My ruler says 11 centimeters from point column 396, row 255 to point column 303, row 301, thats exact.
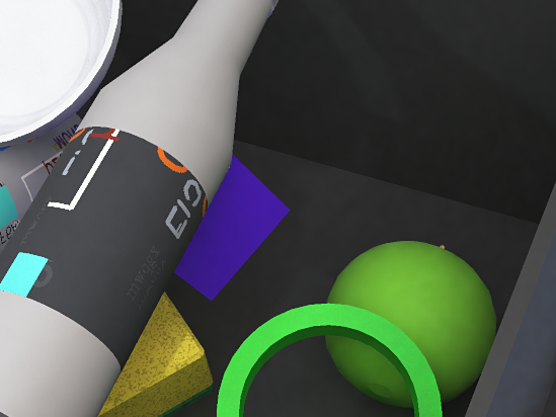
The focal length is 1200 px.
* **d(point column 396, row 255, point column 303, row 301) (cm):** 11
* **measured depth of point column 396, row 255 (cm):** 64.1
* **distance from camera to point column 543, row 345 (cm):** 54.8
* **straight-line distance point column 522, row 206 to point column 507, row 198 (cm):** 1
